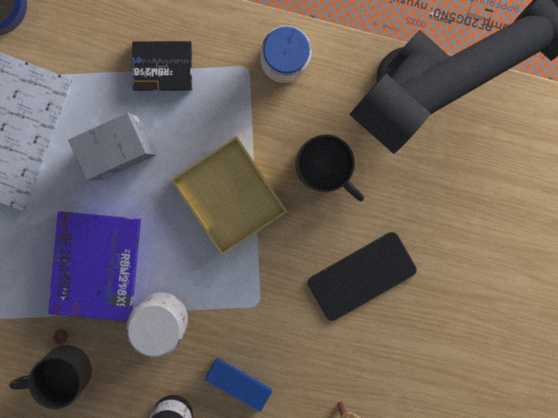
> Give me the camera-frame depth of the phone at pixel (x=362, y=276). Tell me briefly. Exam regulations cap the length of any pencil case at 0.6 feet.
Looks like 5.9 feet.
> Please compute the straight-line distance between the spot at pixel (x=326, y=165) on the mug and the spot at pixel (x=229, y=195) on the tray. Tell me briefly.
Roughly 0.5 feet.
